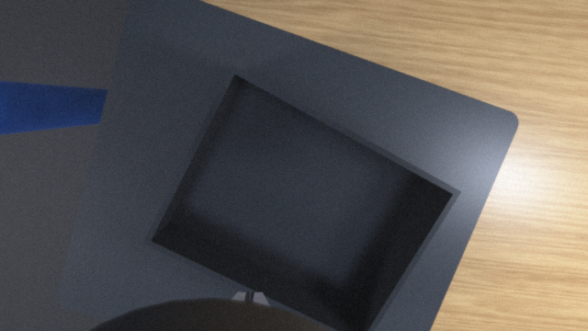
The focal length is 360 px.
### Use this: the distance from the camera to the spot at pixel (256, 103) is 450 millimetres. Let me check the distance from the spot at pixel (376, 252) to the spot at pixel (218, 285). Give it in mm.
222

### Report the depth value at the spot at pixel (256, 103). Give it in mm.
450

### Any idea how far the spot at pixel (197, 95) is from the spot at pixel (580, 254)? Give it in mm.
567

